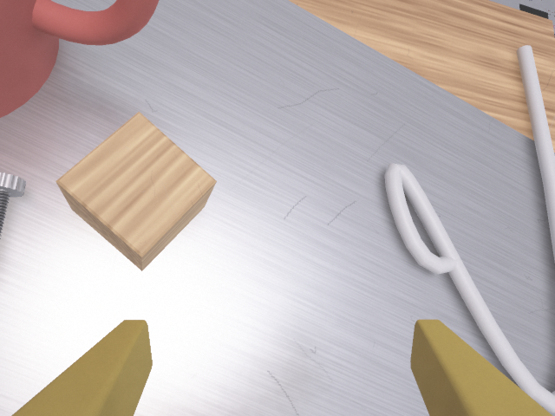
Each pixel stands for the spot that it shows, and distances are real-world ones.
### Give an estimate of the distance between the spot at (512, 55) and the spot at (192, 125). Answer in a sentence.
The Euclidean distance from the spot at (512, 55) to the spot at (192, 125) measures 17.4 centimeters.

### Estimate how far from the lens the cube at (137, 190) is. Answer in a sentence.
Measured from the camera, the cube at (137, 190) is 12.5 centimeters away.

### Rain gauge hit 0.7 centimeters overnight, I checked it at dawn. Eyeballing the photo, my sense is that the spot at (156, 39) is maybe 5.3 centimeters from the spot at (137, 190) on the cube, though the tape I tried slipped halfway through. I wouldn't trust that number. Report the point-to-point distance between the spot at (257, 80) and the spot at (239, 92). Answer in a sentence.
Taking depth into account, the spot at (257, 80) and the spot at (239, 92) are 1 centimeter apart.

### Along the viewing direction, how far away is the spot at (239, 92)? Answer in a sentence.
Measured from the camera, the spot at (239, 92) is 17.9 centimeters away.

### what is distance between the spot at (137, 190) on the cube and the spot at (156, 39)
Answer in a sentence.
Between the spot at (137, 190) on the cube and the spot at (156, 39), the distance is 7.9 centimeters.

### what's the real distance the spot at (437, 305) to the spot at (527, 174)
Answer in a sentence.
The straight-line distance between the spot at (437, 305) and the spot at (527, 174) is 8.5 centimeters.

